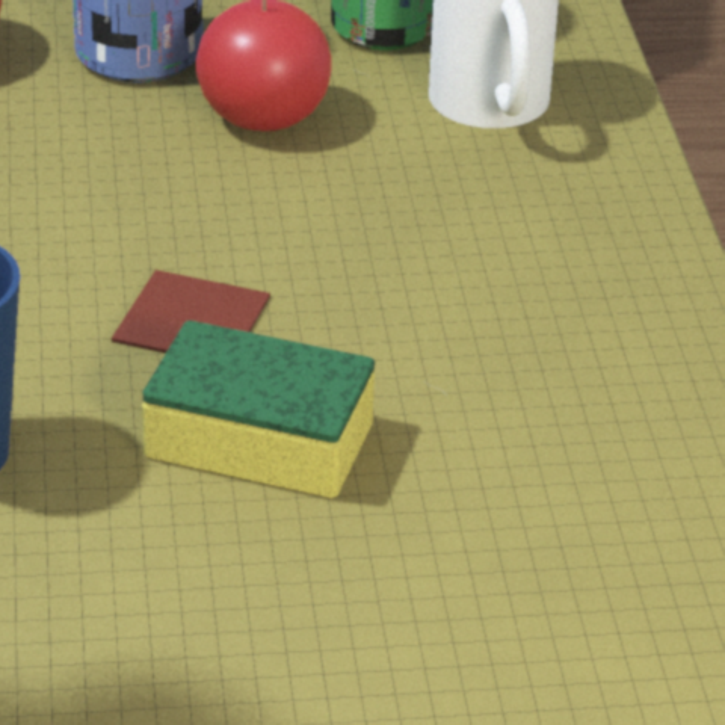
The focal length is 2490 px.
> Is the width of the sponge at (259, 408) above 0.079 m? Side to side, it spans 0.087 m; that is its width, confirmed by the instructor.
yes
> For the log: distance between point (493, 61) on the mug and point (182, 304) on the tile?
0.299 m
